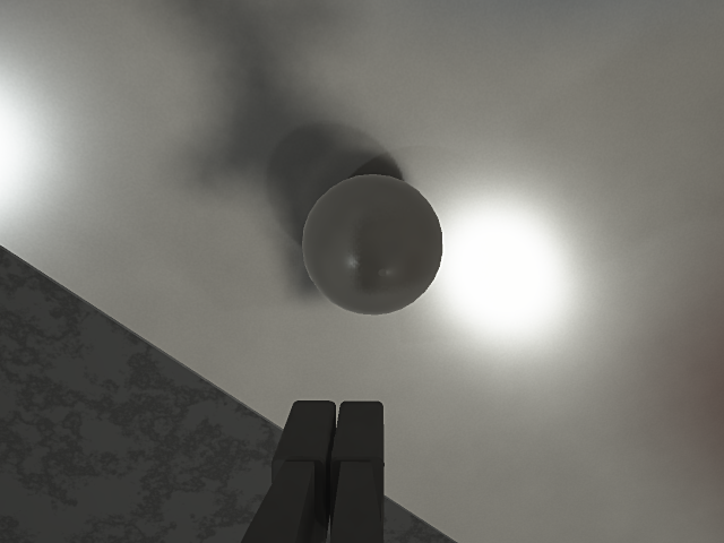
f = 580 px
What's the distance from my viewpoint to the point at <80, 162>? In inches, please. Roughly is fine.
Relative to the camera, the point at <80, 162> sits at a depth of 6 inches.

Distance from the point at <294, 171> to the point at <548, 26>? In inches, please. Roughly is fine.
Between the point at <548, 26> and the point at <294, 171>, the distance is 3 inches.

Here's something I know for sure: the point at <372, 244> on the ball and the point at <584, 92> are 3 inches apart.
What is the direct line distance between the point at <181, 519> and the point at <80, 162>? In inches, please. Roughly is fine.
Straight-line distance, the point at <181, 519> to the point at <80, 162>: 35 inches.

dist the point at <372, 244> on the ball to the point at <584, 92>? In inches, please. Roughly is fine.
Measured point to point, the point at <372, 244> on the ball and the point at <584, 92> are 3 inches apart.

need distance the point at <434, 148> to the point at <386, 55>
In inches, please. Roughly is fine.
Measured point to point, the point at <434, 148> and the point at <386, 55> are 1 inch apart.

